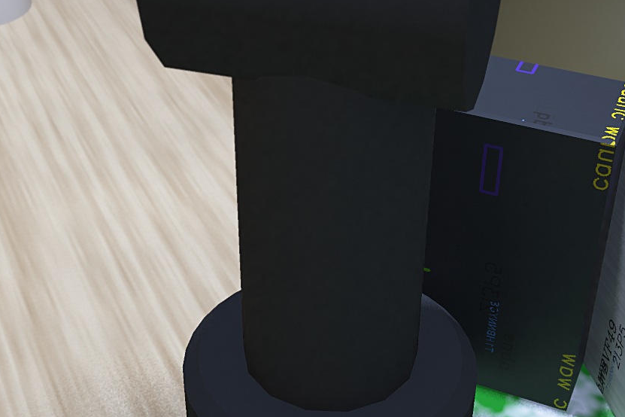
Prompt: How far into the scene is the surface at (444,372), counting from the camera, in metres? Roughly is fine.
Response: Around 0.26m

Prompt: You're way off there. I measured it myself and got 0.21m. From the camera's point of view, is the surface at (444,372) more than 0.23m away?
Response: No

